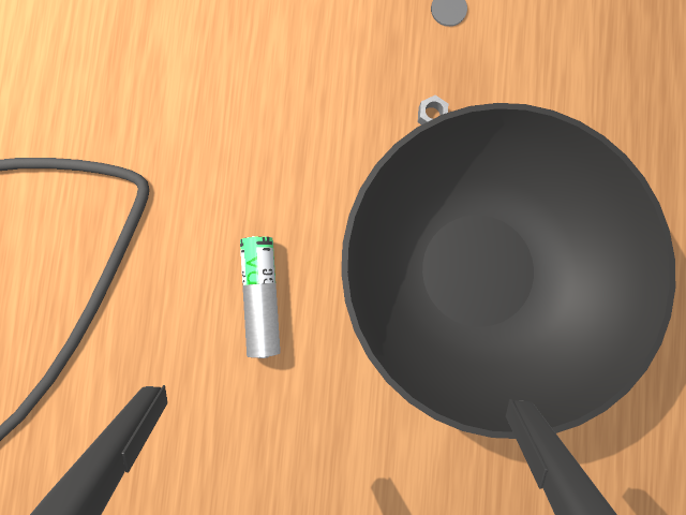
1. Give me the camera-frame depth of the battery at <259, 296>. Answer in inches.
9.1
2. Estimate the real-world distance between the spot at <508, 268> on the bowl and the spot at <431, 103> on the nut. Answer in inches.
4.2
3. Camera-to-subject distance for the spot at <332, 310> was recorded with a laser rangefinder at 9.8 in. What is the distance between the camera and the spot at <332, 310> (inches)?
9.8
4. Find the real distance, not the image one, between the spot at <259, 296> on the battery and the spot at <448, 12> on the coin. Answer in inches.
8.1
